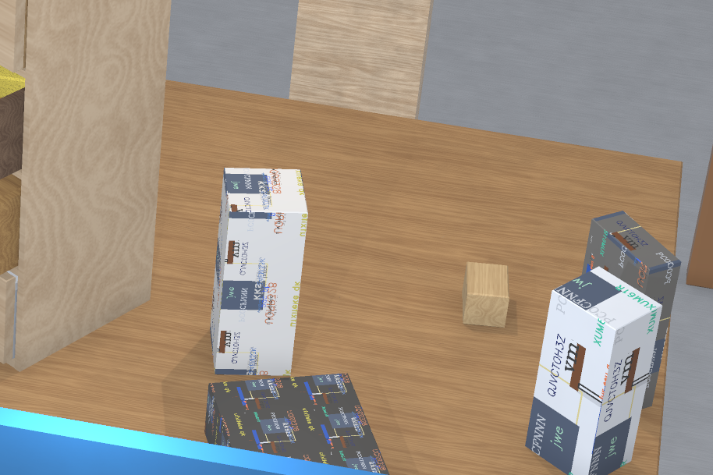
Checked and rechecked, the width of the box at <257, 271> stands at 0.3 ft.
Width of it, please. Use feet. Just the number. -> 0.3
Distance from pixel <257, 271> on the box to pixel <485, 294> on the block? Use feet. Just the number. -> 1
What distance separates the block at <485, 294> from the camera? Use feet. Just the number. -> 9.8
